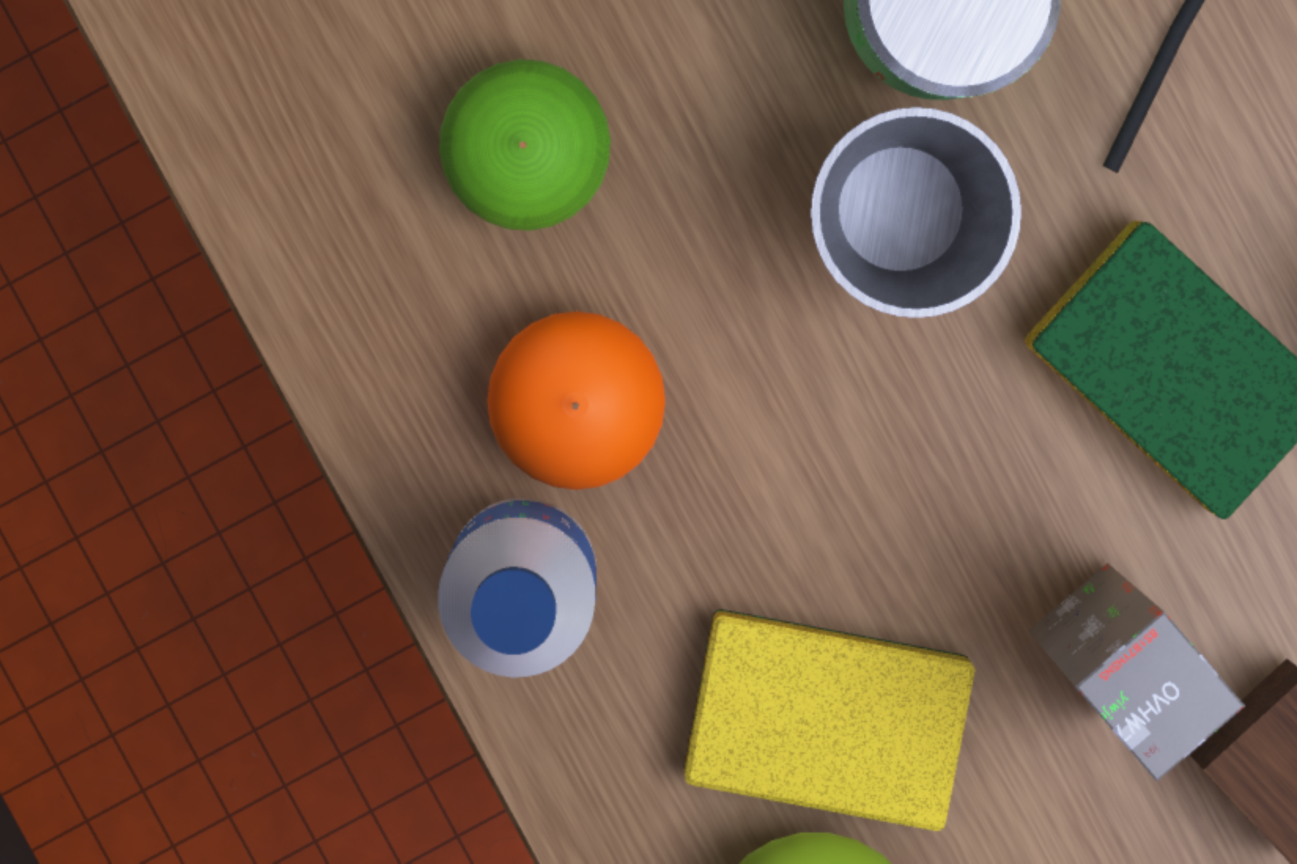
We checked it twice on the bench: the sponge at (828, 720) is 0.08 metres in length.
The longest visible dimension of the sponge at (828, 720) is 0.08 metres.
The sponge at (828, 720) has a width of 0.05 metres.
